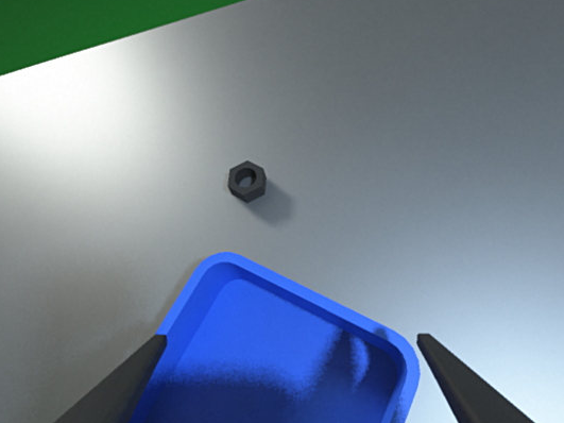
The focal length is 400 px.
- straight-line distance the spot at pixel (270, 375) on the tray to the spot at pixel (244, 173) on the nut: 11 cm.
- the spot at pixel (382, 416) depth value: 17 cm.
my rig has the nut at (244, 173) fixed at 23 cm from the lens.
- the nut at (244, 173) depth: 23 cm.
